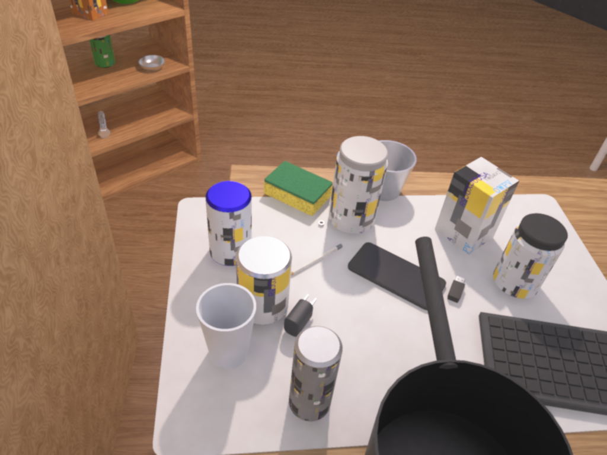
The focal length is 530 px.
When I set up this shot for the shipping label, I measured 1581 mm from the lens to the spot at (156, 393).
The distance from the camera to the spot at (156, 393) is 1581 mm.
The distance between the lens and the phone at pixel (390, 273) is 997 mm.
